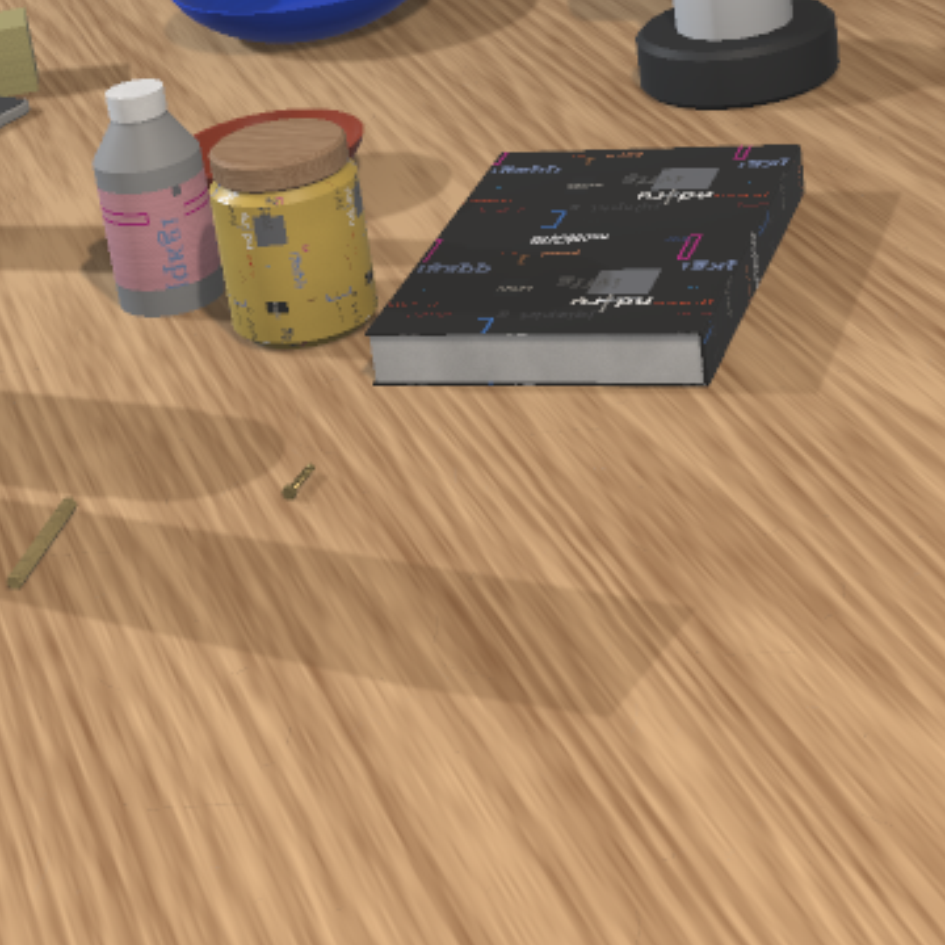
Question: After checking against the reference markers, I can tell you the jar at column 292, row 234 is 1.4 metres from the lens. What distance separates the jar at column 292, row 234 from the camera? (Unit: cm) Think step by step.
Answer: Depth ~ 140.0 cm, as given
There's nothing to calculate: the depth is 140.0 cm.
